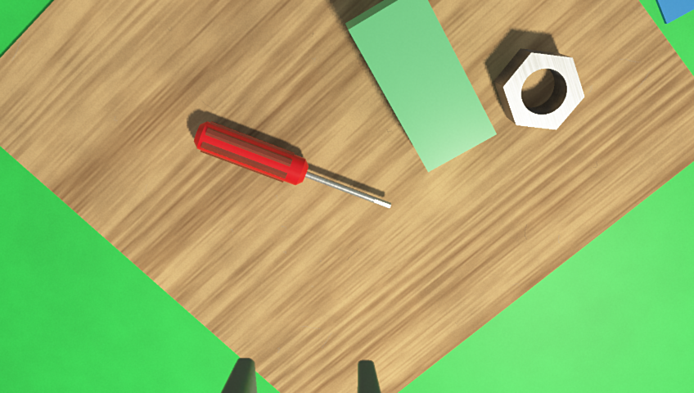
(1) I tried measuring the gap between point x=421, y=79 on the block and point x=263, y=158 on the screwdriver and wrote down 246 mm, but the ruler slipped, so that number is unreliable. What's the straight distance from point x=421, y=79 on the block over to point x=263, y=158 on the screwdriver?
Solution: 97 mm
